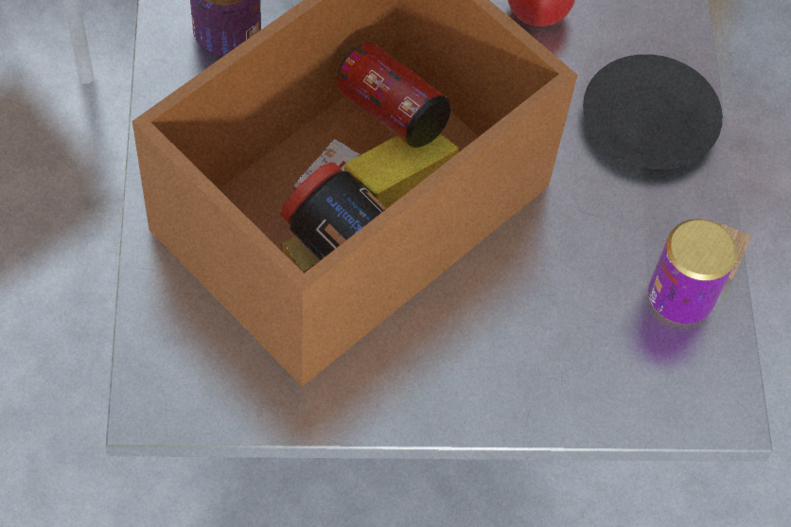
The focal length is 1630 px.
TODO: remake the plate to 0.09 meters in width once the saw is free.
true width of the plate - 0.16 meters.
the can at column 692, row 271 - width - 0.07 meters.
